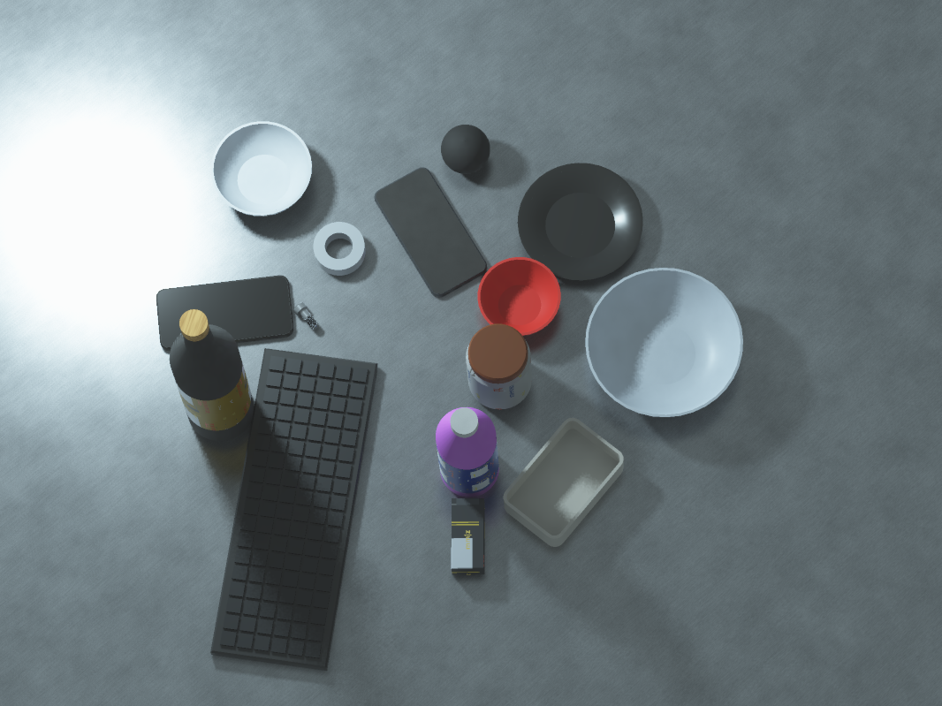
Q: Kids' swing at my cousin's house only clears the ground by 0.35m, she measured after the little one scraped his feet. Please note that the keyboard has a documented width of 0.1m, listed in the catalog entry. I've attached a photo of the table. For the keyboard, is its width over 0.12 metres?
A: No
